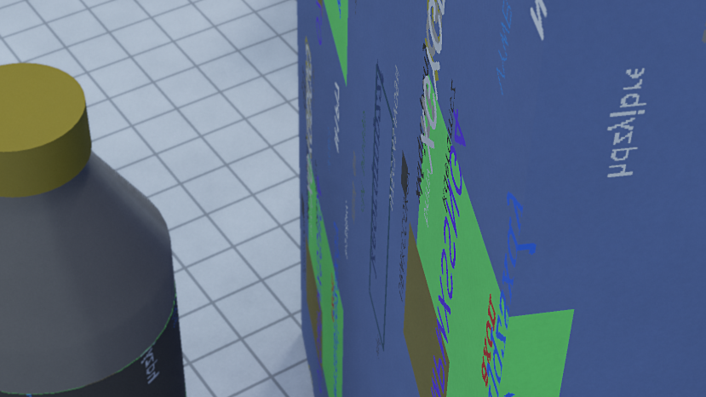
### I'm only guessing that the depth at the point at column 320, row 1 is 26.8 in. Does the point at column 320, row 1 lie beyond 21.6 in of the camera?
No

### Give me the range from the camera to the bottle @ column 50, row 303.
About 12.8 in from the camera.

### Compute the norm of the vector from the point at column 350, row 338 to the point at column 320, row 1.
About 3.1 in.

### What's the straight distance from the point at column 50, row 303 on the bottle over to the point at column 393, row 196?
Just about 4 in.

